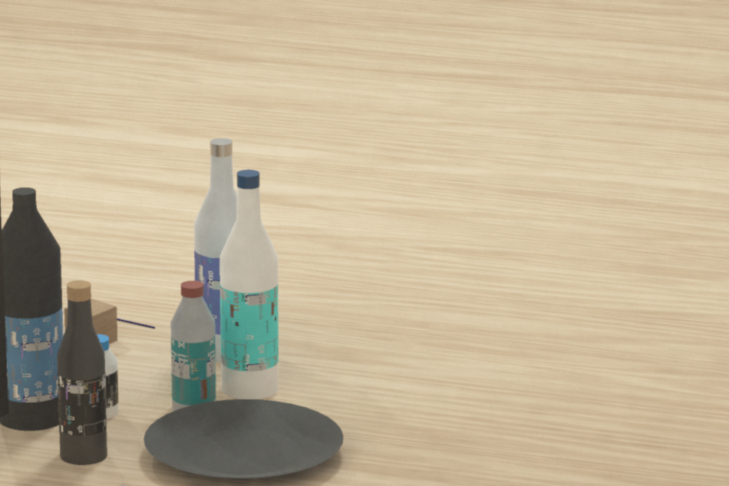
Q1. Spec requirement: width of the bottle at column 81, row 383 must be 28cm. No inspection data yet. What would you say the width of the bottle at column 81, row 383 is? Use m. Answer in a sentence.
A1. Width-wise, the bottle at column 81, row 383 comes in at 0.06 metres.

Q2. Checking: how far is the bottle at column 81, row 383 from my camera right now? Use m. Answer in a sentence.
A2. The depth at the bottle at column 81, row 383 is 4.05 metres.

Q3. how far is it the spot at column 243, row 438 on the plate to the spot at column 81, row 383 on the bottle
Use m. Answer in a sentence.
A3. From the spot at column 243, row 438 on the plate to the spot at column 81, row 383 on the bottle it is 0.24 metres.

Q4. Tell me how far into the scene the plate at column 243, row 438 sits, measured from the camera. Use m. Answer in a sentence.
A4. Relative to the camera, the plate at column 243, row 438 sits at a depth of 4.15 metres.

